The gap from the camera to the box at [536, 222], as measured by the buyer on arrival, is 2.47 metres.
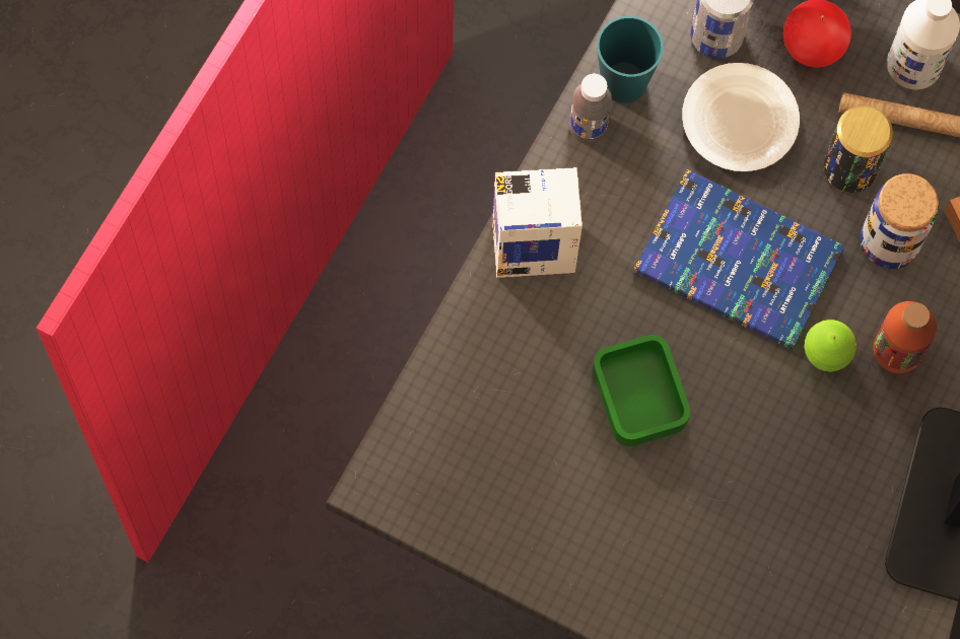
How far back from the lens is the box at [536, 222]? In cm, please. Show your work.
Depth = 247.0 cm (from the question)
Answer: 247.0 cm
